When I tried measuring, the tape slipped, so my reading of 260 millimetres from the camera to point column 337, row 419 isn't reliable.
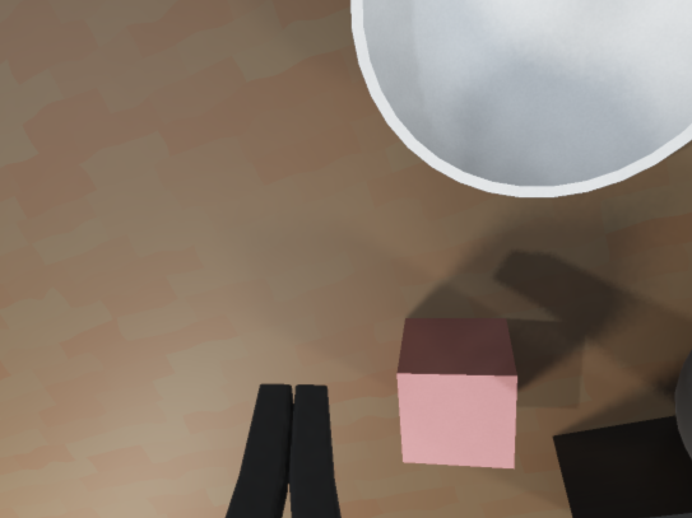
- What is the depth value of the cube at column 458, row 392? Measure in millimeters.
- Around 168 millimetres
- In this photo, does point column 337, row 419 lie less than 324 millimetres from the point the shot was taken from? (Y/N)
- Y
